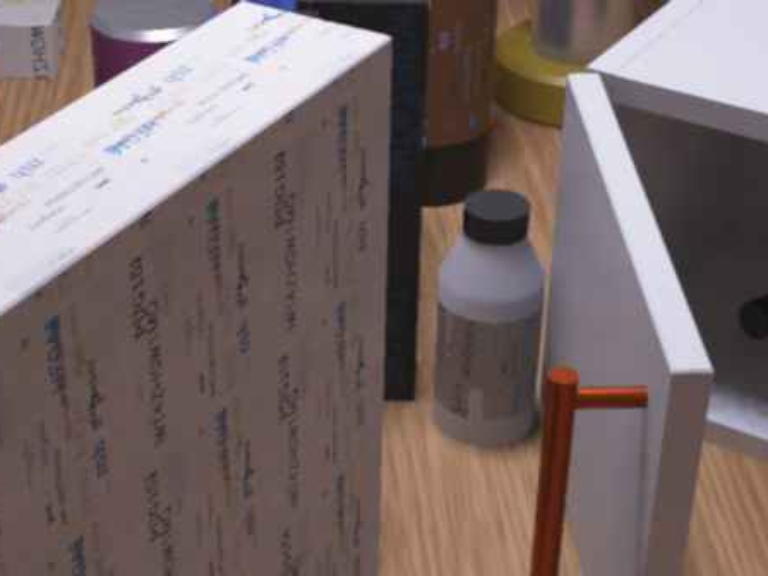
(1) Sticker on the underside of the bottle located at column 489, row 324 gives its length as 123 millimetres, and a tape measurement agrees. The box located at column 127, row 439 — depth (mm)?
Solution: 447 millimetres
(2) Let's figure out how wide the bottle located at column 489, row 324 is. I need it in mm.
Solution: 48 millimetres
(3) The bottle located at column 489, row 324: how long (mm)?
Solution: 123 millimetres
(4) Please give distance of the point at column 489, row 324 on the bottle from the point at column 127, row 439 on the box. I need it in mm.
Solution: 364 millimetres
